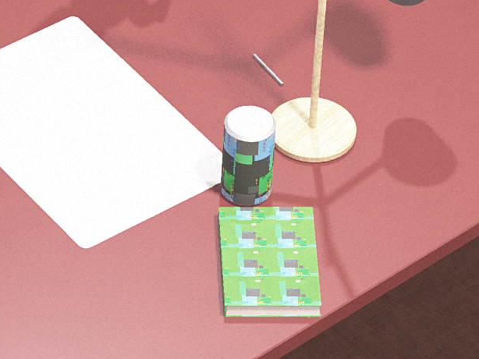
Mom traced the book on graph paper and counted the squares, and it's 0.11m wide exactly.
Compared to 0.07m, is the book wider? yes
